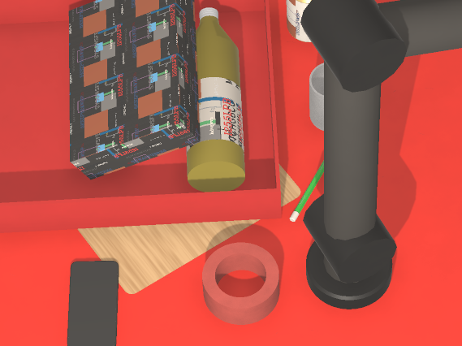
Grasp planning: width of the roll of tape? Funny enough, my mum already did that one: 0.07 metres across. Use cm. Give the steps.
Actual size = 7.0 cm (as stated)
Answer: 7.0 cm
